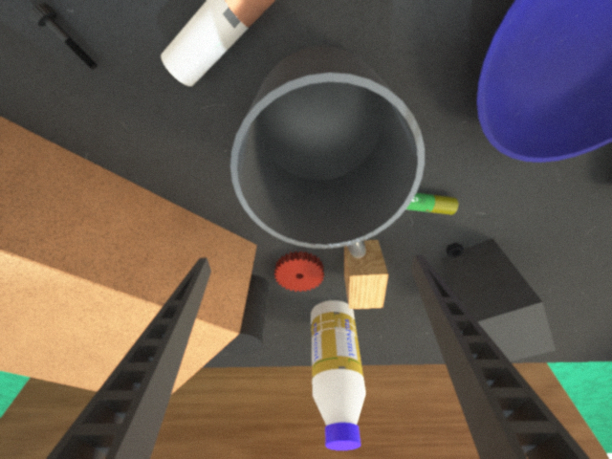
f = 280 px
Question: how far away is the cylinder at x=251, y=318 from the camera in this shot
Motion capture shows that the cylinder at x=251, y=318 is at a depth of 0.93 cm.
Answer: I think there's been a mix-up: it looks like 25.6 cm, not 0.93 cm.

